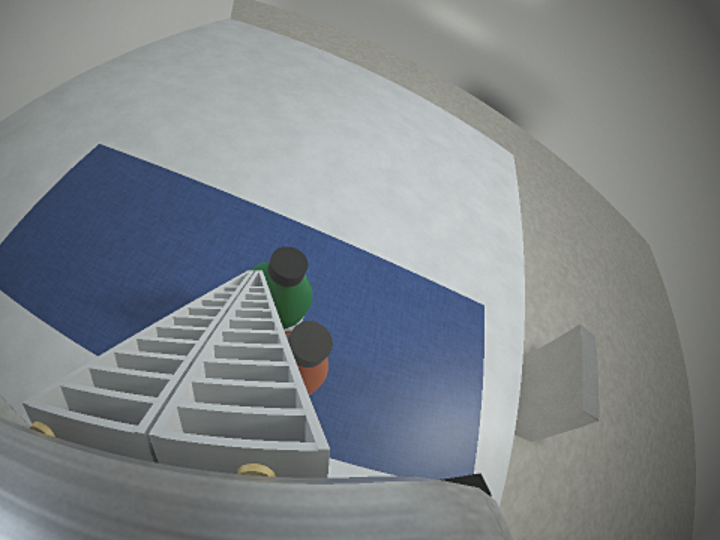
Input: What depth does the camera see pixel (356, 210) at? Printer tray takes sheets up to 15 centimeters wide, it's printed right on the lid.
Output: about 54.3 centimeters
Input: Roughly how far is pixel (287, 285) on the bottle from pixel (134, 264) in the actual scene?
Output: about 23.1 centimeters
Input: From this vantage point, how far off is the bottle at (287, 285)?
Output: about 26 centimeters
